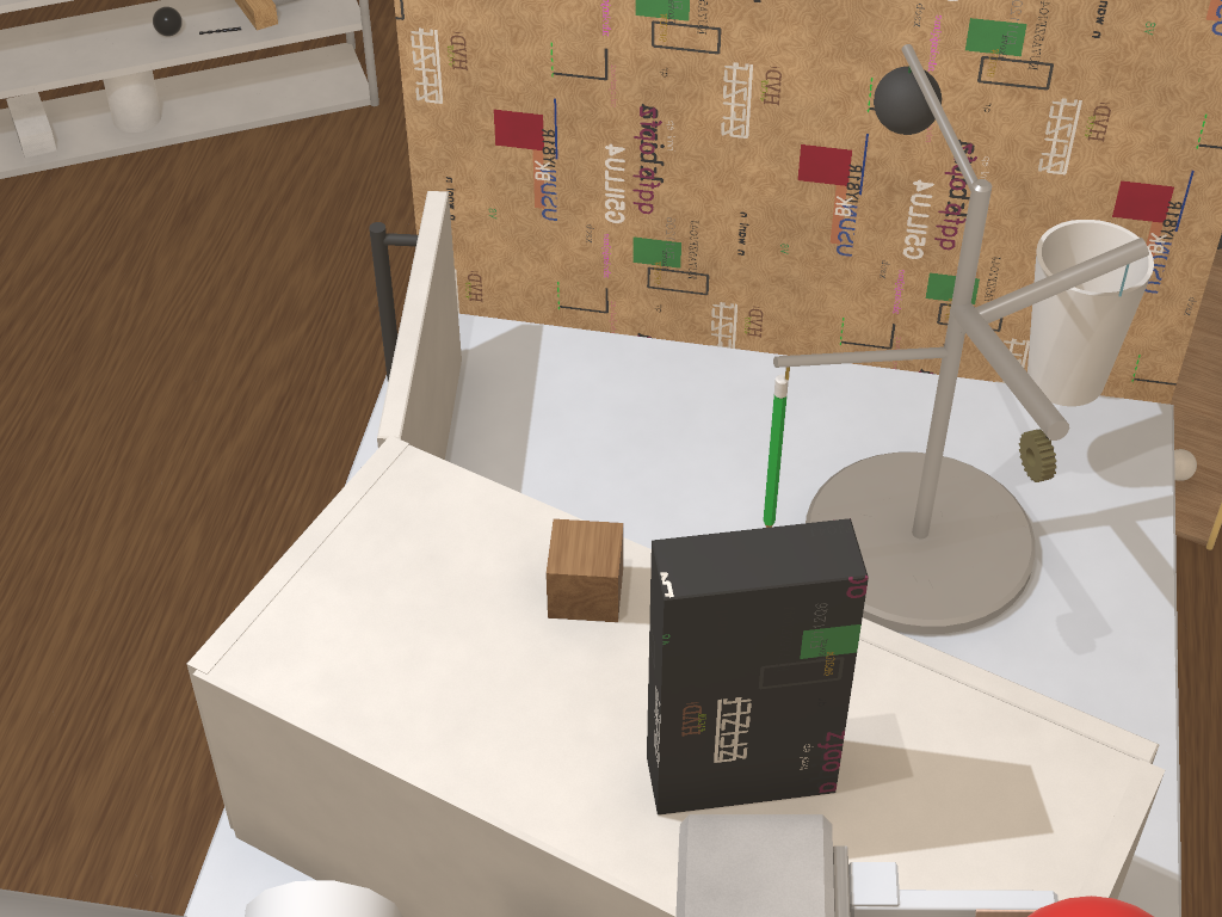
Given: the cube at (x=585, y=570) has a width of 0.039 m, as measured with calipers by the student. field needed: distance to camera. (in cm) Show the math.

Actual size = 3.9 cm (from the question)
Endpoints: (546, 568), (622, 572)
Size in pixels = √((622 − 546)² + (572 − 568)²) = 76 px
Focal length ≈ 1940 px
Distance from the camera = focal length × actual size ÷ size in pixels = 1940 × 3.9 ÷ 76 = 99.6 cm
